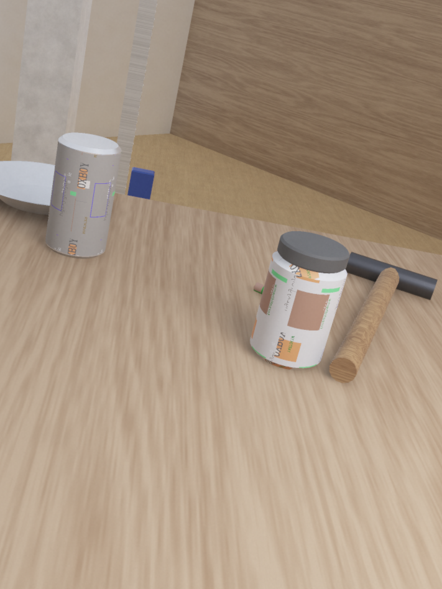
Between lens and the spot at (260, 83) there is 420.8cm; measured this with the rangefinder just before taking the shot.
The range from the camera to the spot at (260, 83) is 420.8cm.
